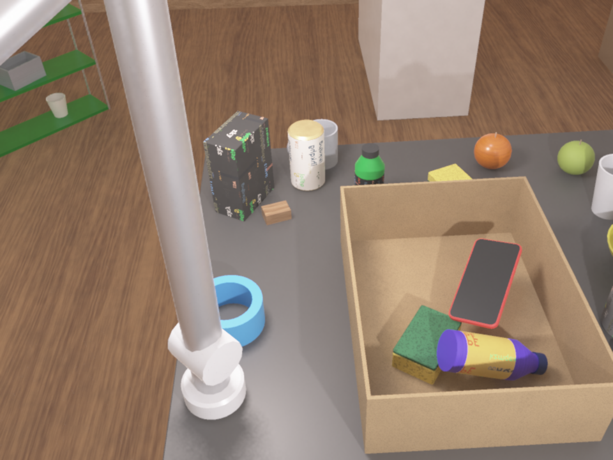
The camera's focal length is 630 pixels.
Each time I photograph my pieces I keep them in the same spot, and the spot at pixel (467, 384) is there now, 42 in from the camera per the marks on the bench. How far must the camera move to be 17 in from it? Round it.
25 in
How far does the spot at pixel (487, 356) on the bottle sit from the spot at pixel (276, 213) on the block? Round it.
about 22 in
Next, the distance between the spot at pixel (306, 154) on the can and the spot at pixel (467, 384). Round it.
about 24 in
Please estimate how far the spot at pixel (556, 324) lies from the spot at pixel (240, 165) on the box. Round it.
about 27 in
